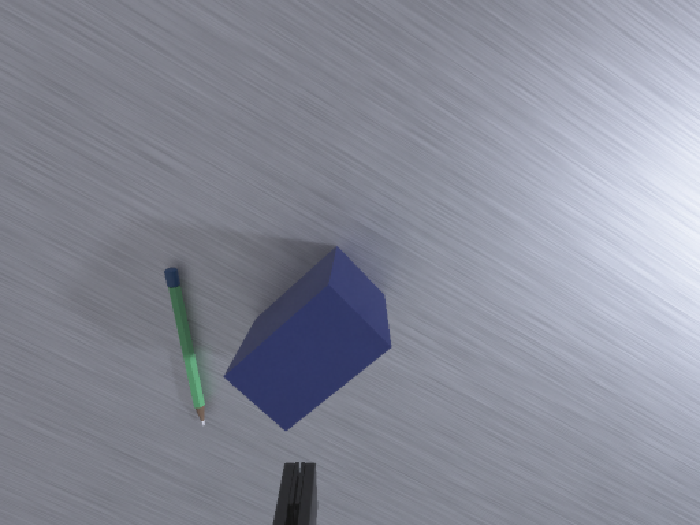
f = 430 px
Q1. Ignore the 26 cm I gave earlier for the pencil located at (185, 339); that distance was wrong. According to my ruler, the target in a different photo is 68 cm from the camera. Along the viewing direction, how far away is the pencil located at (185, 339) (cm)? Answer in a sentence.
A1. I'd estimate 26.1 cm.

